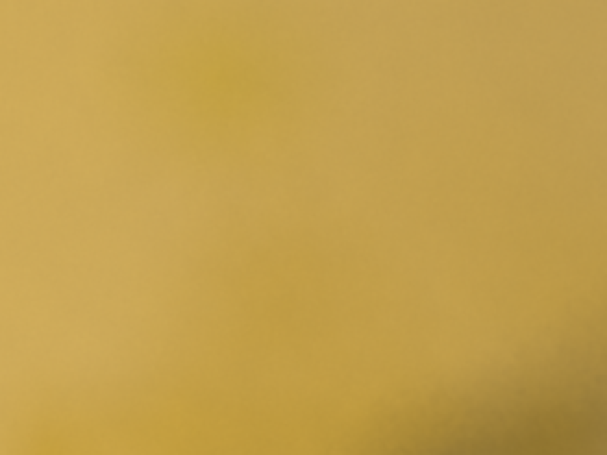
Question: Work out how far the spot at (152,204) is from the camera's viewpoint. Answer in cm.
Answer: About 16.9 centimetres

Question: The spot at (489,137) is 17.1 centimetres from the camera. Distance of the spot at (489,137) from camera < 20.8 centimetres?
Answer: Yes

